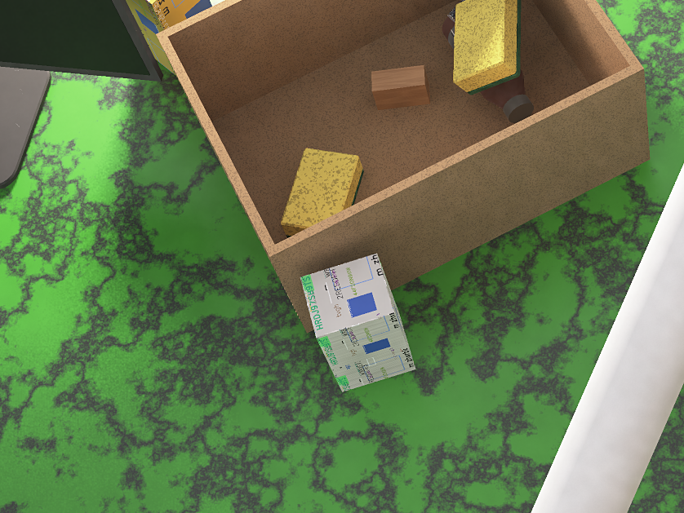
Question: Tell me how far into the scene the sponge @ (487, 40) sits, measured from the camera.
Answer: Roughly 177 centimetres.

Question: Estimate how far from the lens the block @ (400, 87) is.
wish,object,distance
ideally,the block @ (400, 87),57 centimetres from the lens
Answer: Roughly 183 centimetres.

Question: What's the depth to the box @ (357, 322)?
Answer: Roughly 161 centimetres.

